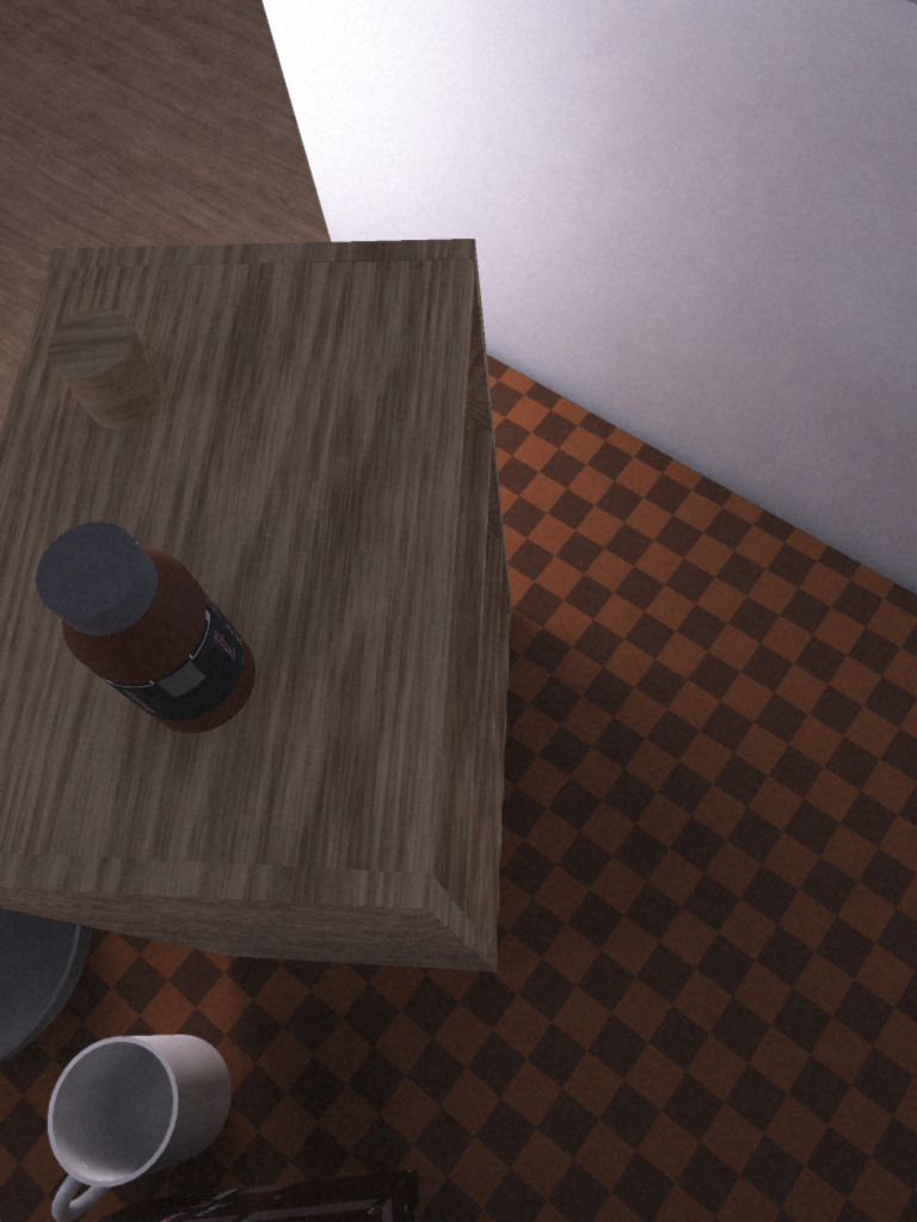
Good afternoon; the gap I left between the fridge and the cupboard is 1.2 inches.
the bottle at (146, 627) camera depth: 11 inches
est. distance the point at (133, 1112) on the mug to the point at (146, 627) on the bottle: 21 inches
